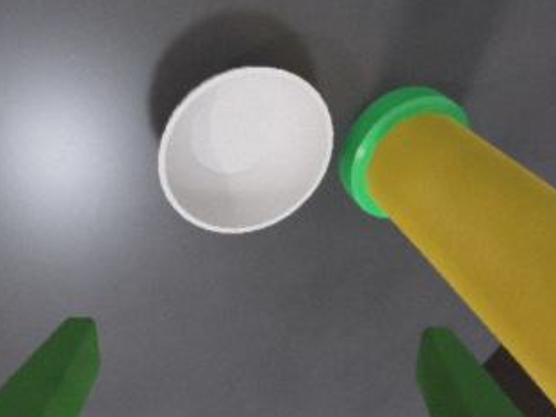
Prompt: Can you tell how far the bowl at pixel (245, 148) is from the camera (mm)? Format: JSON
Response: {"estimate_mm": 323}

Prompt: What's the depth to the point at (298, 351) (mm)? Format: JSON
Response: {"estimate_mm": 455}

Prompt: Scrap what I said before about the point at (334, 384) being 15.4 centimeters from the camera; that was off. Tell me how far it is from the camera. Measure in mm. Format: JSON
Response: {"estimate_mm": 501}

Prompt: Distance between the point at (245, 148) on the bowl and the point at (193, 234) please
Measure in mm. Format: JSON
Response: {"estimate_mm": 68}

